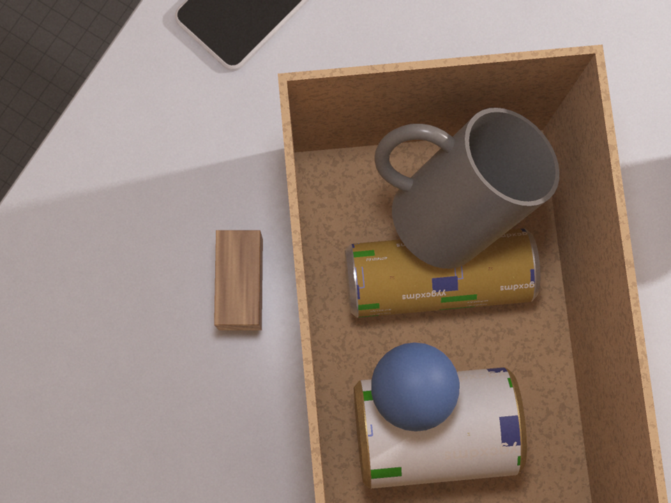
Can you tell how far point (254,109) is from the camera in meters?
0.855 metres
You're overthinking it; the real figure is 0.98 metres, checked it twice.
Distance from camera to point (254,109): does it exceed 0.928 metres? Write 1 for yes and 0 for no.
1
